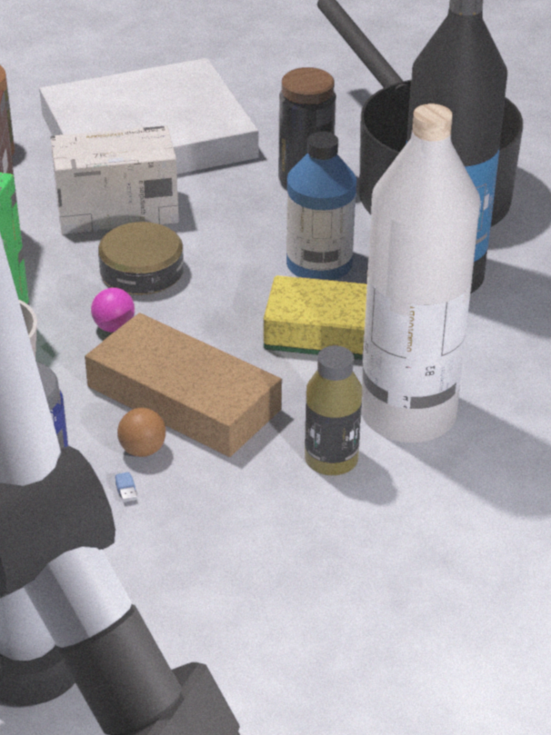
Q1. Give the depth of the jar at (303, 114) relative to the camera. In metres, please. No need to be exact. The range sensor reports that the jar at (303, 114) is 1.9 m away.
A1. Based on your figure, 1.9 m.

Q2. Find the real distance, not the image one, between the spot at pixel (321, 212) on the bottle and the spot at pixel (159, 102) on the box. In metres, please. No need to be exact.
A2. 0.4 m

